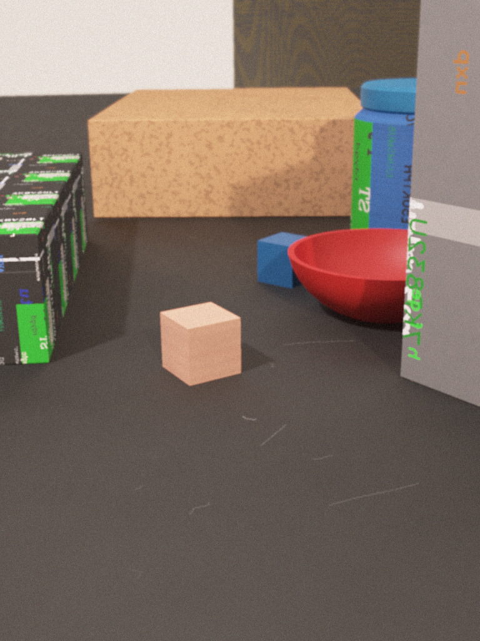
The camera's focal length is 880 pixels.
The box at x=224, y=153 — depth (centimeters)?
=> Roughly 64 cm.
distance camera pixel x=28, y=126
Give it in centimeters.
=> Roughly 118.4 cm.
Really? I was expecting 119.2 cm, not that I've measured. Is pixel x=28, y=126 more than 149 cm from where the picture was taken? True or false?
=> False.
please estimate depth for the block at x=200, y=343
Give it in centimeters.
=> Roughly 36.4 cm.
